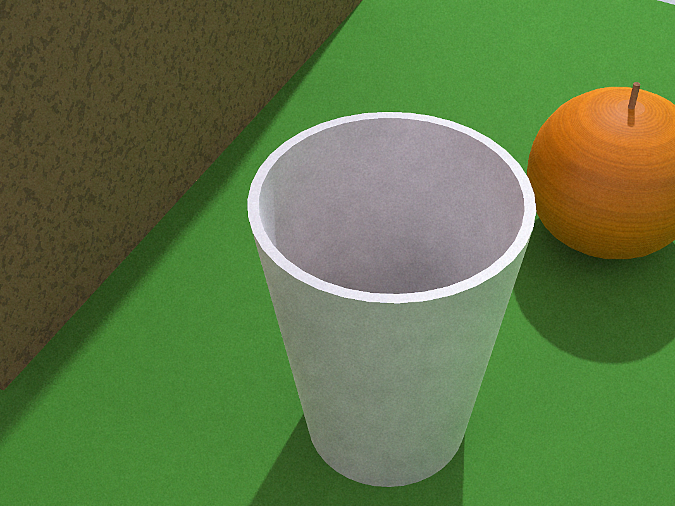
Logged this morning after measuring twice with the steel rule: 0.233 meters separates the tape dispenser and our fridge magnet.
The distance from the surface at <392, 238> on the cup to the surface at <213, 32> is 0.141 meters.
